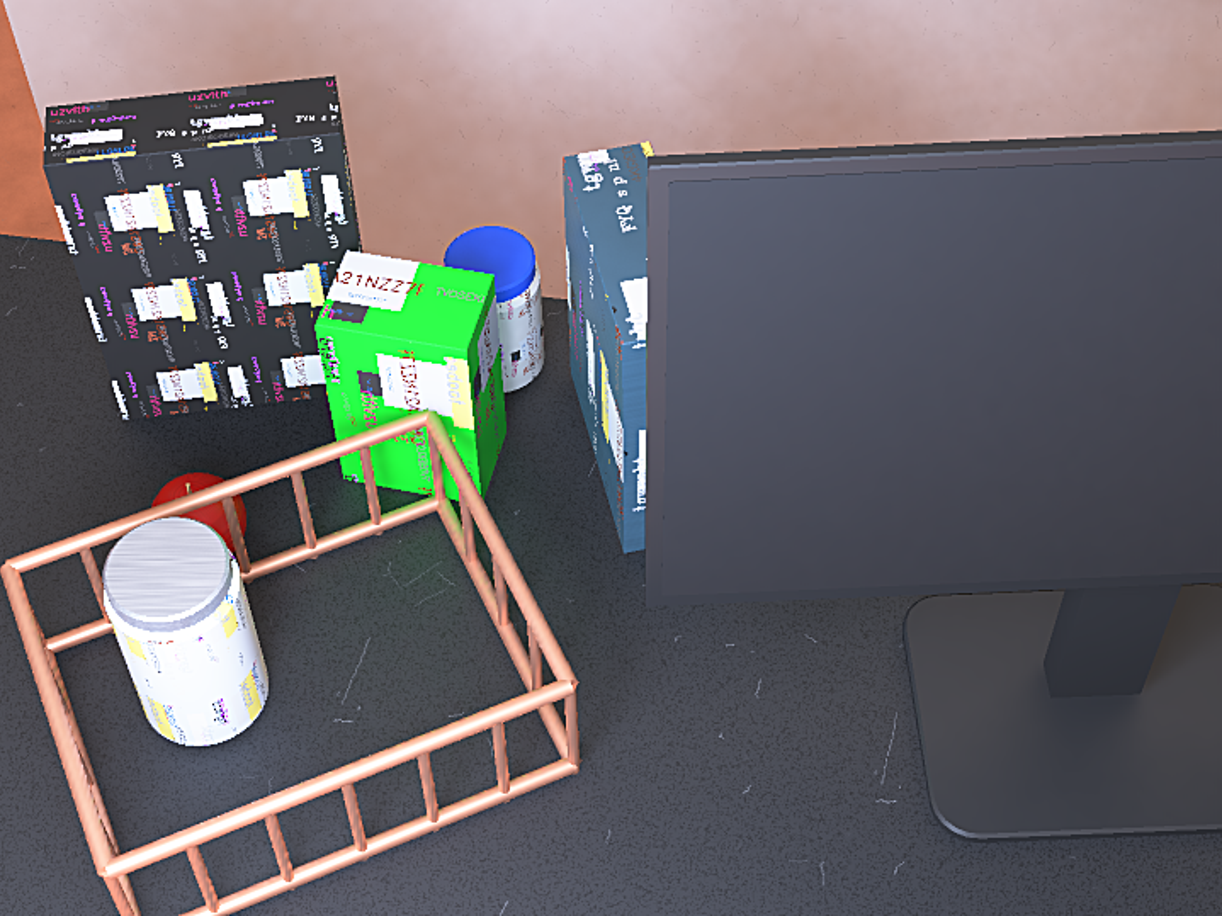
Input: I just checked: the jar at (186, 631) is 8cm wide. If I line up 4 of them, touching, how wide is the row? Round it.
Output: 32cm
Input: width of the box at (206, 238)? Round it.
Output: 19cm
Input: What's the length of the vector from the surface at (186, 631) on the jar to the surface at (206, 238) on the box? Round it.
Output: 29cm
